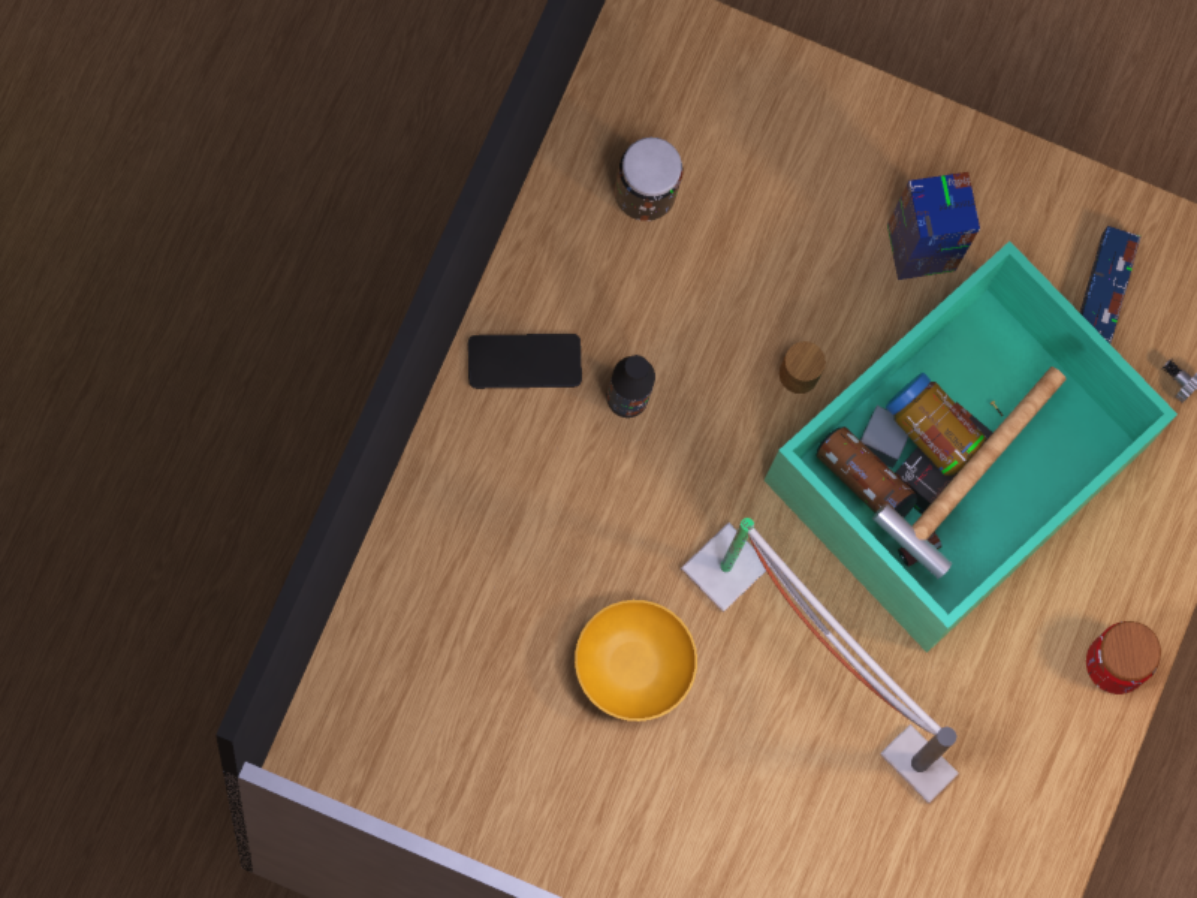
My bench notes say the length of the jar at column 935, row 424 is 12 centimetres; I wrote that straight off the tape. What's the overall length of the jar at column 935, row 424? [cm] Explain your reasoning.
True size ≈ 12.0 cm (your figure)
No estimate is needed, so the answer is 12.0 cm.
